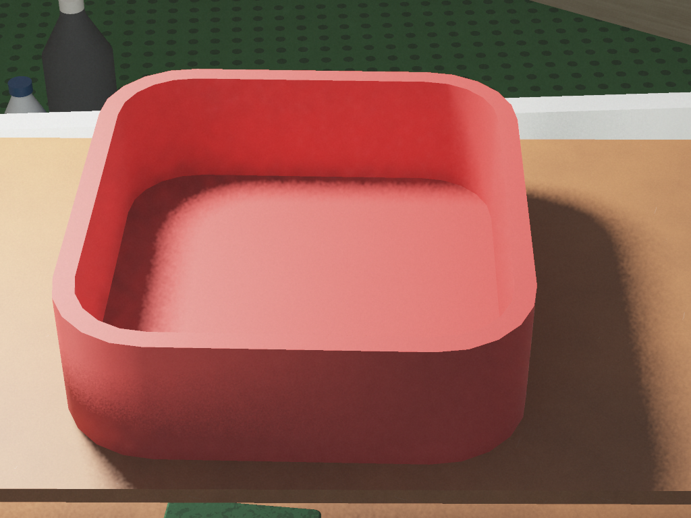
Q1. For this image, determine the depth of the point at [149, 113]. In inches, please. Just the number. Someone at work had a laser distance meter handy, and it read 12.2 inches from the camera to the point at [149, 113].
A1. 12.2

